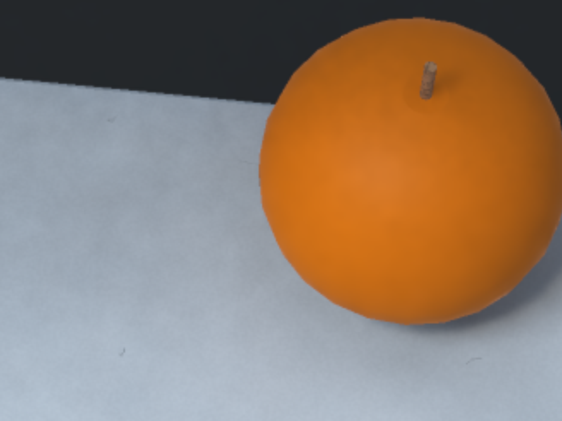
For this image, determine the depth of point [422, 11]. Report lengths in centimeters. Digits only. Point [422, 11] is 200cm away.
200
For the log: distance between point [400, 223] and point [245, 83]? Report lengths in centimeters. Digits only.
132.9
